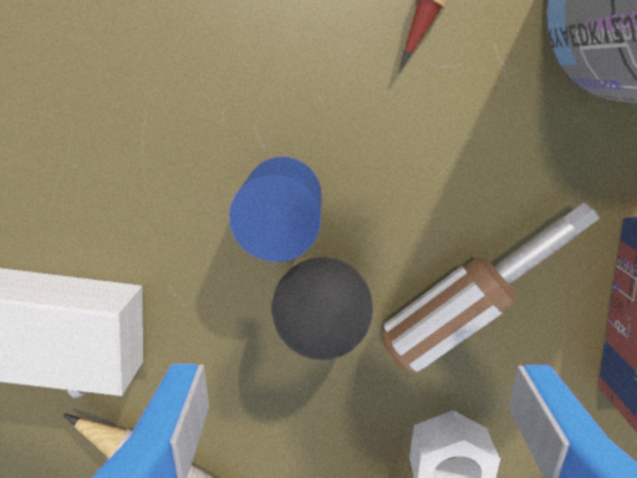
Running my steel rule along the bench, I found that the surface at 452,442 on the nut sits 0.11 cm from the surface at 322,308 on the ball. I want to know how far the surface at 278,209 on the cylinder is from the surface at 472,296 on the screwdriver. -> 0.087 m
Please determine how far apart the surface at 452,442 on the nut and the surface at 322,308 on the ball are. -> I think there's been a mix-up: it looks like 0.108 m, not 0.11 cm.
